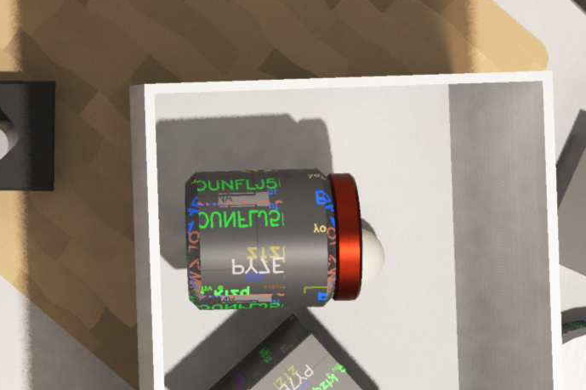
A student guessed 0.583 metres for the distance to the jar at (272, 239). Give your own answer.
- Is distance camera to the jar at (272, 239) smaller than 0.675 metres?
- No
